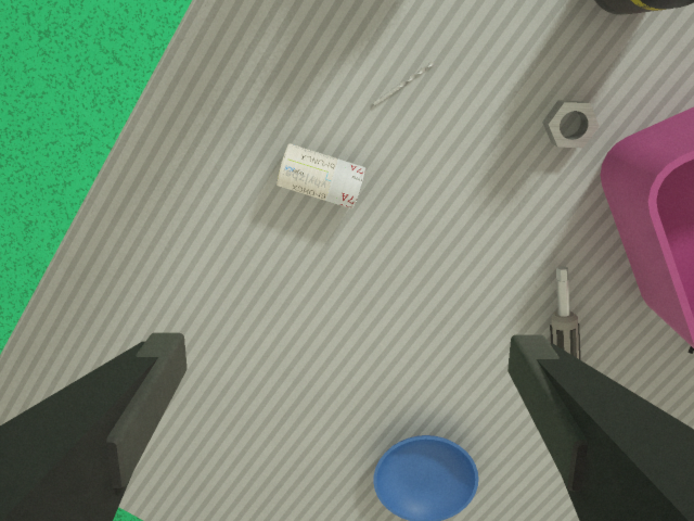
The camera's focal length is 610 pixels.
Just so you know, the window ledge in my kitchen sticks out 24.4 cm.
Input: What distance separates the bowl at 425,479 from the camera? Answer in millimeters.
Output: 566
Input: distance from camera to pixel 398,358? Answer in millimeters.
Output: 530
